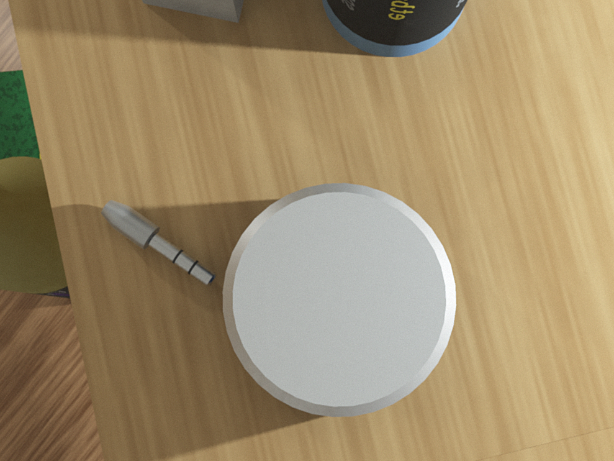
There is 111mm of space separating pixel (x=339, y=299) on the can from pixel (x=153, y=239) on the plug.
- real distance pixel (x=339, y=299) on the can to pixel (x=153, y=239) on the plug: 111mm
